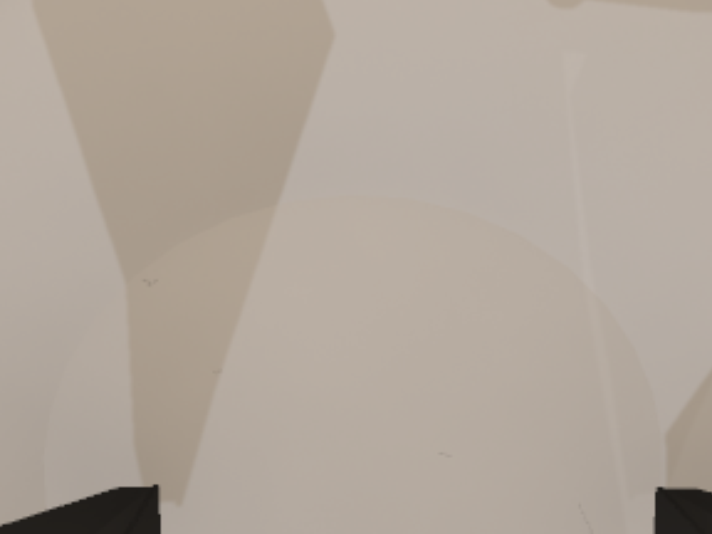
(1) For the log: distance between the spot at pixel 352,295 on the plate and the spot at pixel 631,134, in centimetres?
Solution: That's roughly 5.2 cm.
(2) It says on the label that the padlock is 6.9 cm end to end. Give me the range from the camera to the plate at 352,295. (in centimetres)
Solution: Estimated at 13.5 cm.
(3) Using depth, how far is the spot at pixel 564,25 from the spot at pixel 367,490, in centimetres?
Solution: Roughly 9 cm in a straight line.
